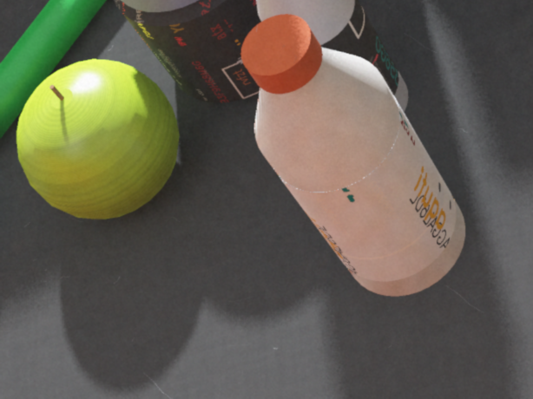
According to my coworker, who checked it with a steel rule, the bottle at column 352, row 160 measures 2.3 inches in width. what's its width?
2.3 inches
